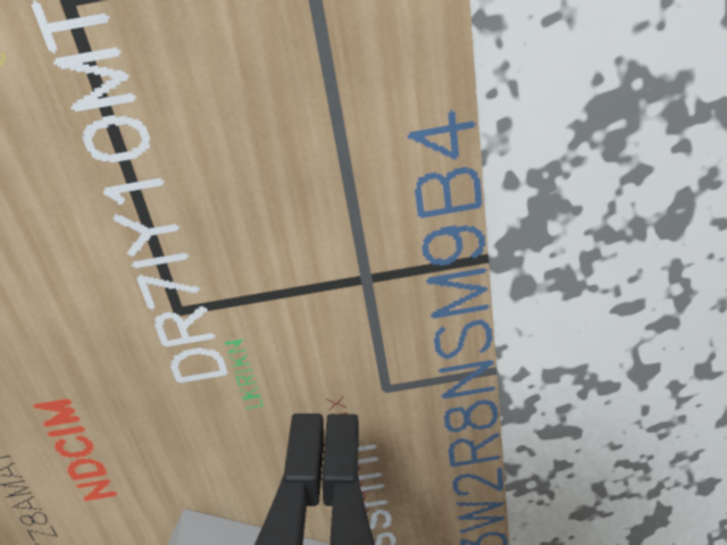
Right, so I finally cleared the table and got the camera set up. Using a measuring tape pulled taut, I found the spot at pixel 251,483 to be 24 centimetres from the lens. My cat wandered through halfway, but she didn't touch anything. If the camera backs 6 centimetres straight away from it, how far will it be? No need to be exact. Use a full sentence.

That comes to 30 centimetres.

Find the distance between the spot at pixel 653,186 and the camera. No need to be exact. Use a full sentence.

The range from the camera to the spot at pixel 653,186 is 19 centimetres.

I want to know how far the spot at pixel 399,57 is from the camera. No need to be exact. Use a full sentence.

Measured from the camera, the spot at pixel 399,57 is 17 centimetres away.

